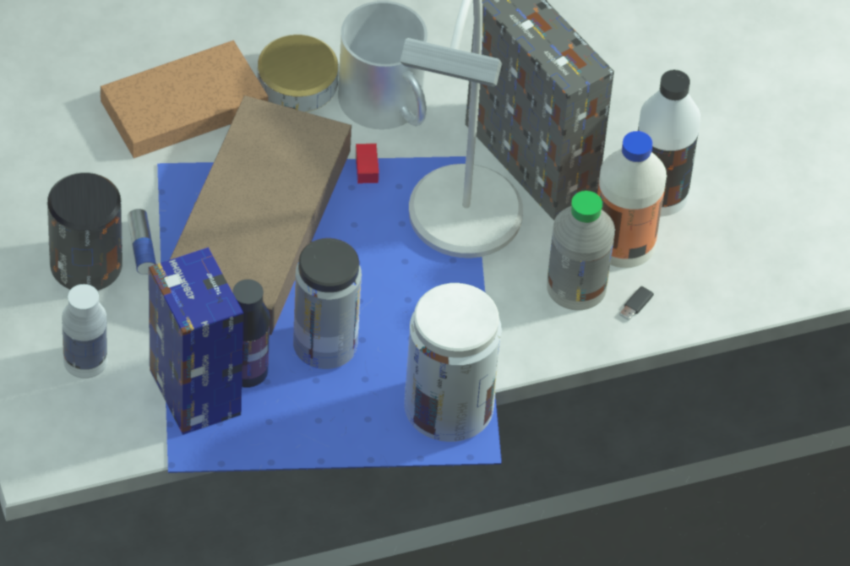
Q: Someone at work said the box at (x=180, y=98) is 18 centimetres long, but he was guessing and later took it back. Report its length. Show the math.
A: Distance from the camera ≈ 436.2 cm
Opposite edges: (113, 123), (254, 74)
Size in the image = √((254 - 113)² + (123 - 74)²) = 149 px
Focal length ≈ 4190 px
True size = distance from the camera × size in the image / focal length = 436.2 × 149 / 4190 = 15.5 cm
